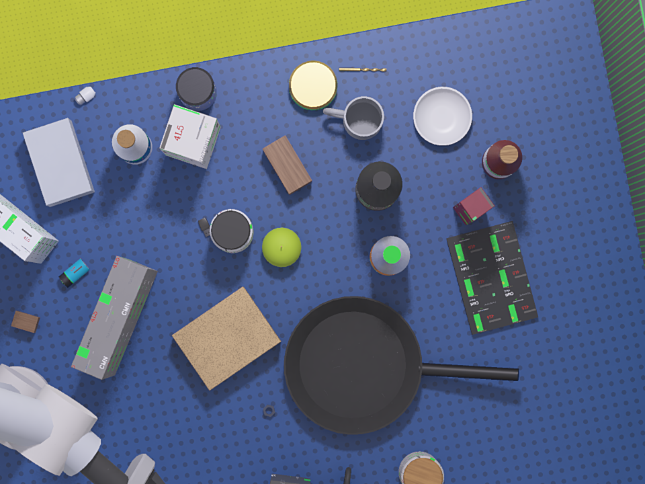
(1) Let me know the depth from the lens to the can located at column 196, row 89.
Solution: Approx. 14.2 feet.
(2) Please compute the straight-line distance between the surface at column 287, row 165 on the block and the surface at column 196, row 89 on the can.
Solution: Approx. 0.7 feet.
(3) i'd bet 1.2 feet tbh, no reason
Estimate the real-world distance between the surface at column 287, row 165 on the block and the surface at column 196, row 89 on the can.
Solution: Approx. 0.7 feet.
